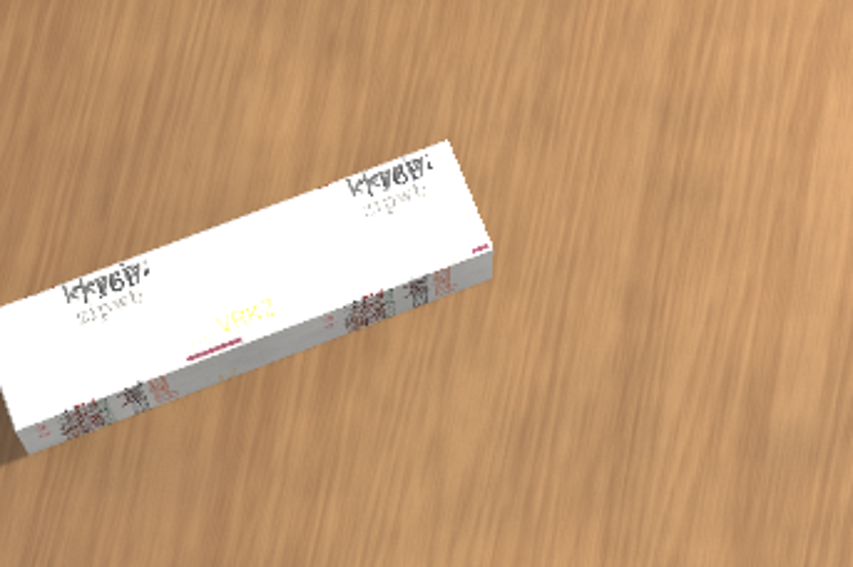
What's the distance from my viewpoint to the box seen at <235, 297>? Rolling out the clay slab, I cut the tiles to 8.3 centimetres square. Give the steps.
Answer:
True size ≈ 17.9 cm
Edge pixels: (1, 386), (473, 208)
Size in the image = √((473 − 1)² + (386 − 208)²) = 504 px
Focal length ≈ 2920 px
Distance = focal length × true size / size in the image = 2920 × 17.9 / 504 = 103.7 cm
